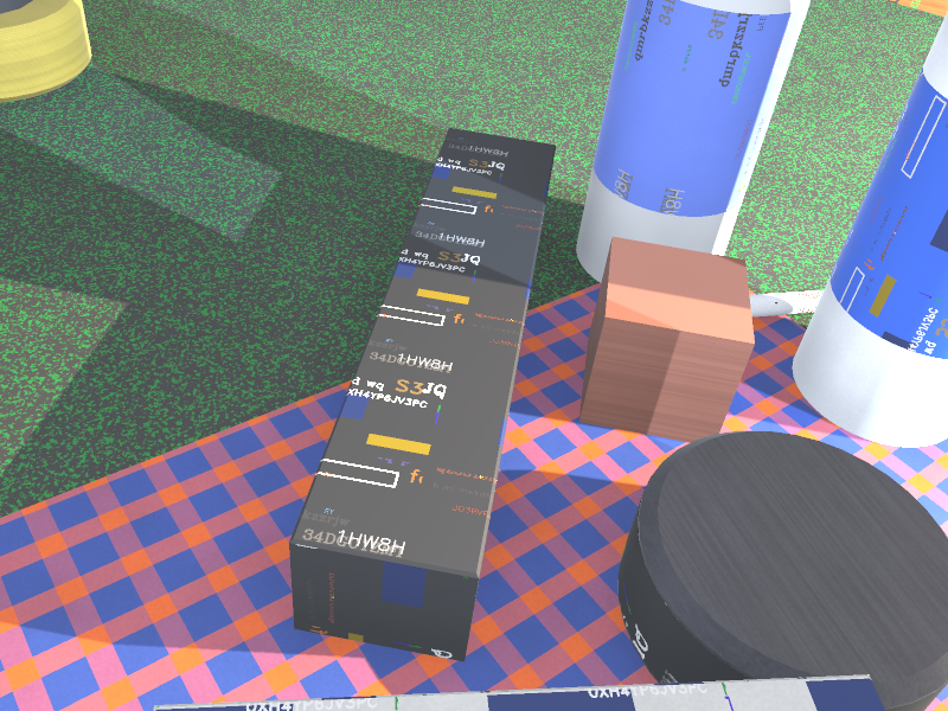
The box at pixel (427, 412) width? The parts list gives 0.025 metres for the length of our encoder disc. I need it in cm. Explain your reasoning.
Depth ≈ 25.1 cm
Endpoints: (354, 375), (510, 403)
Apparent size = √((510 − 354)² + (403 − 375)²) = 158 px
Focal length ≈ 900 px
Real size = depth × apparent size / focal length = 25.1 × 158 / 900 = 4.4 cm
